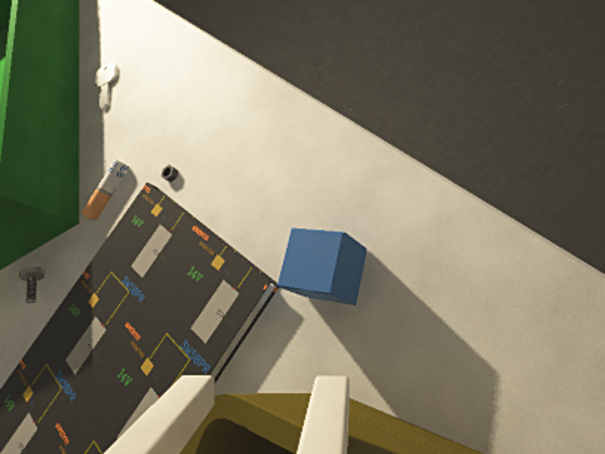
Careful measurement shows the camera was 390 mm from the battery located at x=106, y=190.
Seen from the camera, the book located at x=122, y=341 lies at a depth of 320 mm.
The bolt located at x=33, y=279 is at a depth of 397 mm.
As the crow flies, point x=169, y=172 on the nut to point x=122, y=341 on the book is 134 mm.
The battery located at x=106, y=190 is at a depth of 390 mm.
